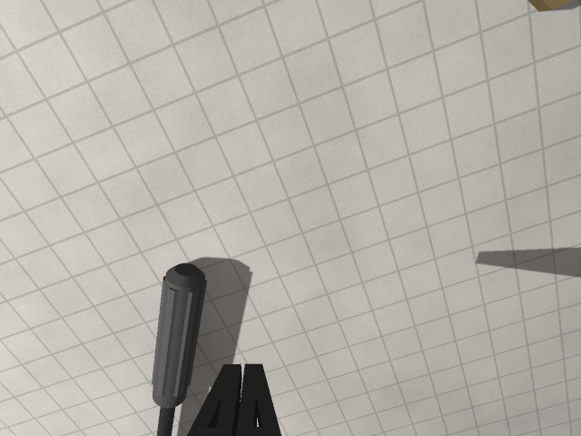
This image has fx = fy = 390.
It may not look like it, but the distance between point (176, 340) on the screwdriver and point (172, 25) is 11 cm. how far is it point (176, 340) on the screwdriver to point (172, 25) 11 cm.
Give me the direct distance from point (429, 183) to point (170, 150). 9 cm.
